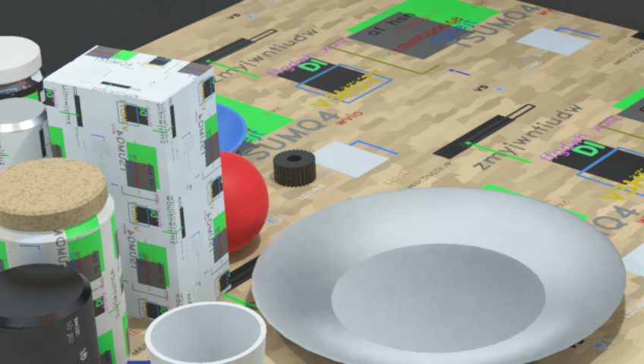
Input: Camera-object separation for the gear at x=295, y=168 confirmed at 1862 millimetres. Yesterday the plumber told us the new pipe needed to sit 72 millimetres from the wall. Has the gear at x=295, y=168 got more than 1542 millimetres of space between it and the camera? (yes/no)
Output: Yes.
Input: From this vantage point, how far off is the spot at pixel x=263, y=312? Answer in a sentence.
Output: The camera is 1598 millimetres from the spot at pixel x=263, y=312.
